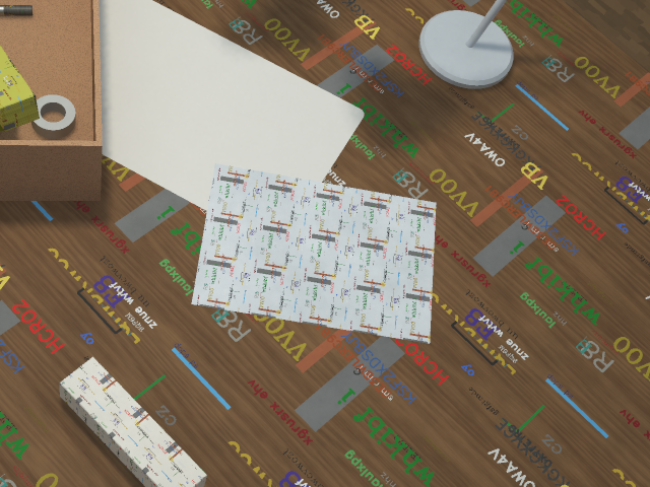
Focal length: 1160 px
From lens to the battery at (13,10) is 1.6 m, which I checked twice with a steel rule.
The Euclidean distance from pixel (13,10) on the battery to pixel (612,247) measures 0.9 m.
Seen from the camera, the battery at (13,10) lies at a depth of 1.6 m.
